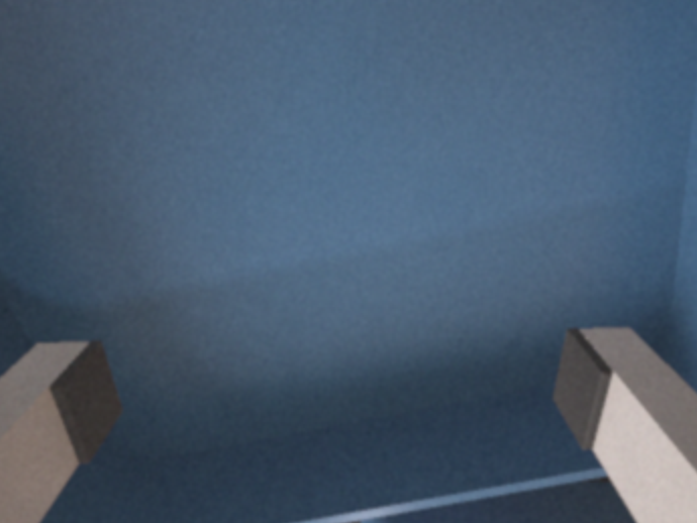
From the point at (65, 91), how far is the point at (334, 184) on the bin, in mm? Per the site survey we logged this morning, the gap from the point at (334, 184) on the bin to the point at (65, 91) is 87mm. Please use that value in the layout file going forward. 87mm.
